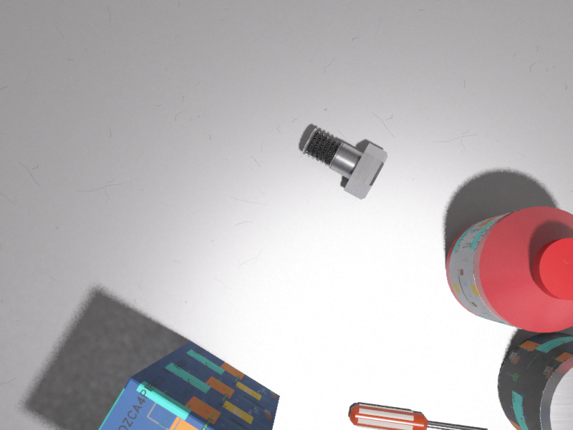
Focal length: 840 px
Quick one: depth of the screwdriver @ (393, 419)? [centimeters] 55
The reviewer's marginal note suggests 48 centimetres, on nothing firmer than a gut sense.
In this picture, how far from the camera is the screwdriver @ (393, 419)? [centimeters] 55
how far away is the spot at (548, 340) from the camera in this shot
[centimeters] 52.6
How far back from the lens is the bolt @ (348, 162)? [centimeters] 55.1
